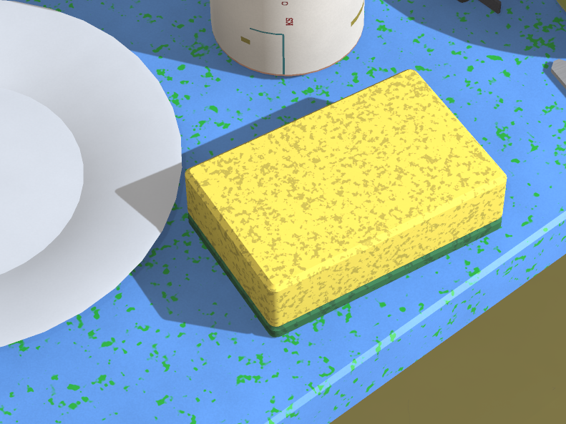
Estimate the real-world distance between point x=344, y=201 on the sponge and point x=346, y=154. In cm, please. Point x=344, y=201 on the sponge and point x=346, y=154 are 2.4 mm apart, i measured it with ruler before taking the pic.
About 2.4 cm, going by the photo. Is 2.4 mm a typo?
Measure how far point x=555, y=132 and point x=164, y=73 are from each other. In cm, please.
Roughly 16.7 cm.
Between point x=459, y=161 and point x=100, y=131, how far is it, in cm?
Approximately 15 cm.
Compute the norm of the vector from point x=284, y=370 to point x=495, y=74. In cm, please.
About 17.5 cm, straight-line.
